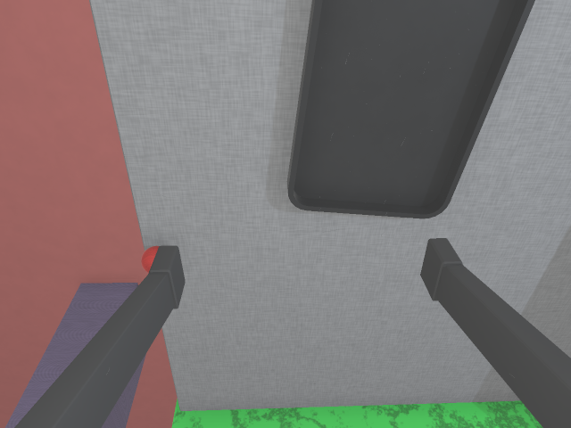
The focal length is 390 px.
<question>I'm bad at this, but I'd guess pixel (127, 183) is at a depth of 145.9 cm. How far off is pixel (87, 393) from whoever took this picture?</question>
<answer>10.3 cm</answer>
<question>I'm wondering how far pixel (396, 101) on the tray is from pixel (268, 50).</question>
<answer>15.3 cm</answer>
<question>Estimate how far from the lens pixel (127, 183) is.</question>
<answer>132.1 cm</answer>
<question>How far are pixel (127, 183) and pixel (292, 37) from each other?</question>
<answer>106.5 cm</answer>
